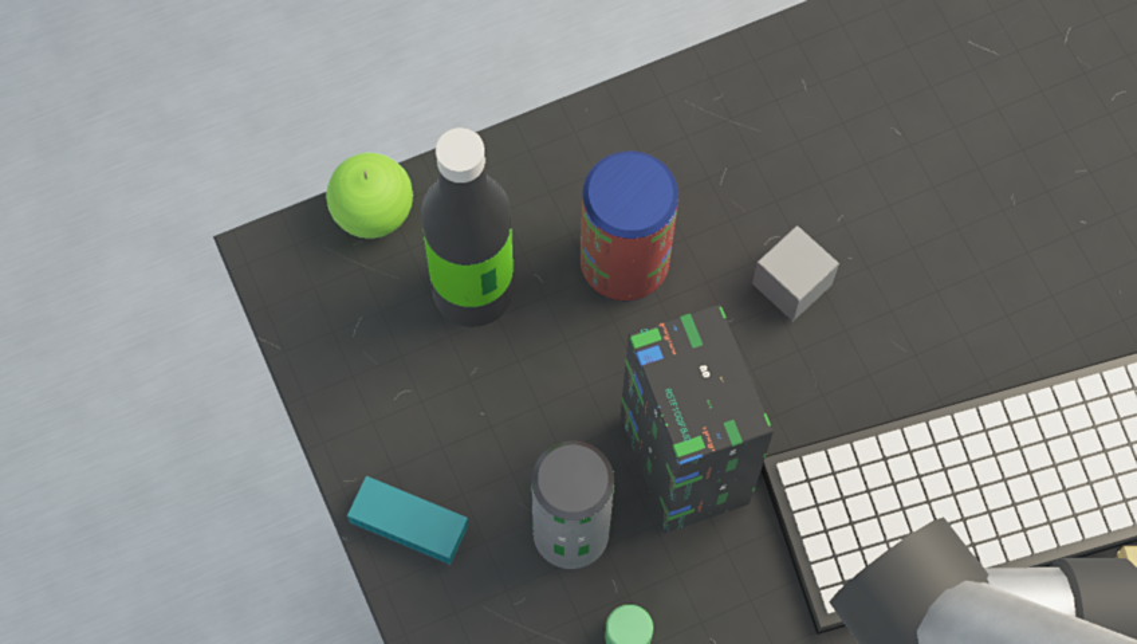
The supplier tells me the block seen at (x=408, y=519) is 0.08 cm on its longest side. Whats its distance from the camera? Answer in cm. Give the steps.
0.08 cm can't be right, so I'll go by the picture.
Physical size ≈ 7.9 cm
Edge pixels: (356, 498), (460, 541)
Size in pixels = sqrt((460 - 356)^2 + (541 - 498)^2) = 113 px
Focal length ≈ 1990 px
Distance from the camera = focal length * physical size / size in pixels = 1990 * 7.9 / 113 = 139.1 cm
